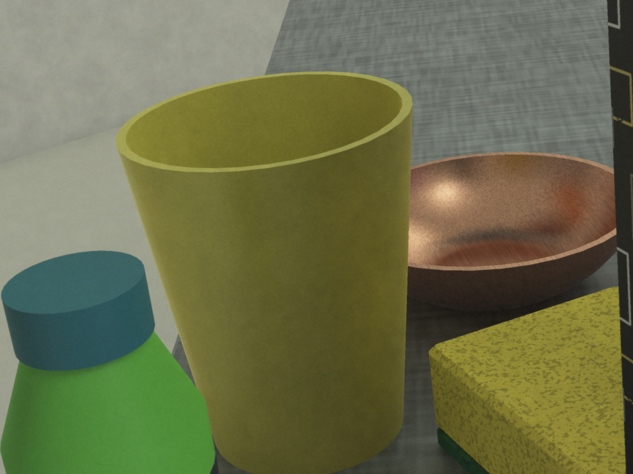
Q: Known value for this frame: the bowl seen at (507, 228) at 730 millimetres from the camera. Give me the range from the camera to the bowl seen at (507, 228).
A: 730 millimetres.
